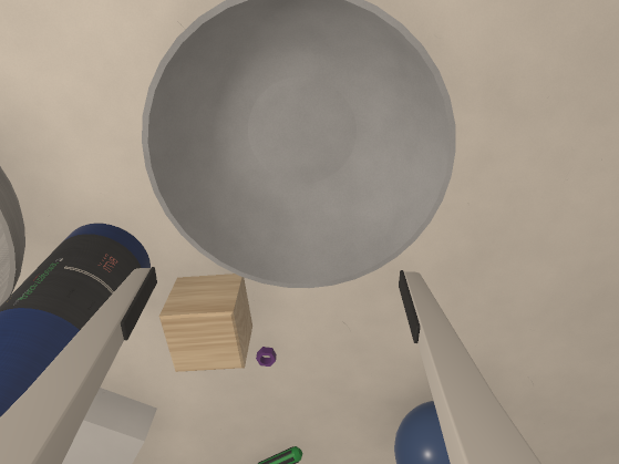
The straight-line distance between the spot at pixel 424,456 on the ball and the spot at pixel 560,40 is 0.272 meters.
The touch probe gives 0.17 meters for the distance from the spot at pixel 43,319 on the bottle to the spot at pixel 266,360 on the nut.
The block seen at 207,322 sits 0.294 meters from the camera.
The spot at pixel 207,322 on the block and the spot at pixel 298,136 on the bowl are 0.123 meters apart.
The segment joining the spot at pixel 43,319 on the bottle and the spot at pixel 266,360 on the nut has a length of 0.17 meters.
